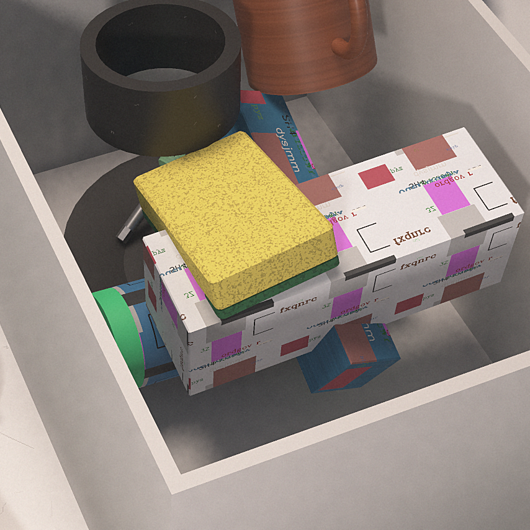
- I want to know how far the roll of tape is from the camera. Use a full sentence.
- The roll of tape has a depth from the camera of 29.9 inches.
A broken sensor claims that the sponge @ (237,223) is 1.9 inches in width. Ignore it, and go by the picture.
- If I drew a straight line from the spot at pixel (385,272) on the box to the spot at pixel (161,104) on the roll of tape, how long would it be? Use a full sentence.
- The vector from the spot at pixel (385,272) on the box to the spot at pixel (161,104) on the roll of tape has a length of 6.2 inches.
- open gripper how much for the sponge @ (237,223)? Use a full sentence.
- The sponge @ (237,223) has a width of 3 inches.
